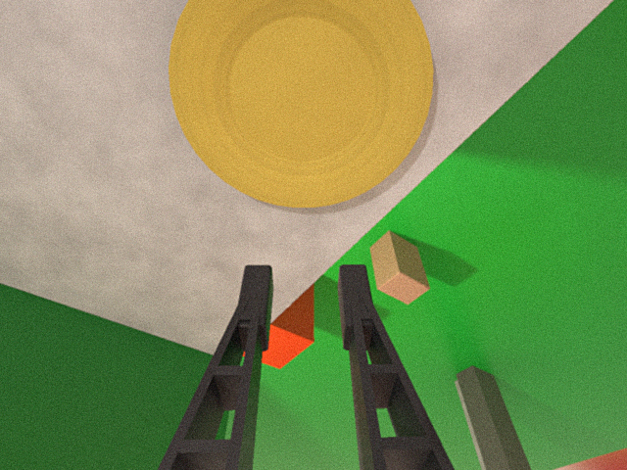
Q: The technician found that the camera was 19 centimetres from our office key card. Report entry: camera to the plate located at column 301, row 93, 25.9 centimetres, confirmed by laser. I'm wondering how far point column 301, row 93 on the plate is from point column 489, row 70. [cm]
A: 13.1
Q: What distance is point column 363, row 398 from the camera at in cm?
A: 9
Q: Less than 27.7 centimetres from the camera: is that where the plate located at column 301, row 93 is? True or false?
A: True
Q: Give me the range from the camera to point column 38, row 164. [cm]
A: 30
